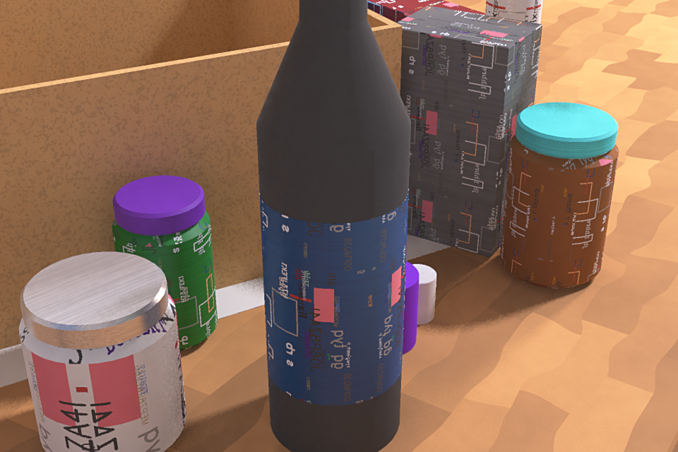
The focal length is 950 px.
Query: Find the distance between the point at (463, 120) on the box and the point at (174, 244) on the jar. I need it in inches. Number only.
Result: 9
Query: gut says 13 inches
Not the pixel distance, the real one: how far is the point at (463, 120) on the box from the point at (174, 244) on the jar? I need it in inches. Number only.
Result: 9
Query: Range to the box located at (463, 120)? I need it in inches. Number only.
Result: 27
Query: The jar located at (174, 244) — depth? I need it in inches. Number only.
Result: 22
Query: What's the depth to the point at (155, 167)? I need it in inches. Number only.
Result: 24
